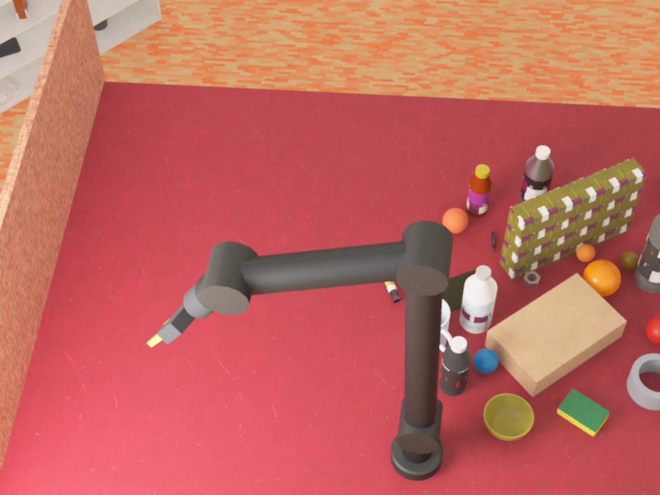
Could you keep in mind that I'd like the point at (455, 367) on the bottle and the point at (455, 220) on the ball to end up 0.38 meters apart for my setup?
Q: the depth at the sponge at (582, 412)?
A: ~2.31 meters
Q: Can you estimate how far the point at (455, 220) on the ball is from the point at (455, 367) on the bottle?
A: ~0.42 meters
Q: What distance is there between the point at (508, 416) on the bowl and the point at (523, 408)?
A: ~0.04 meters
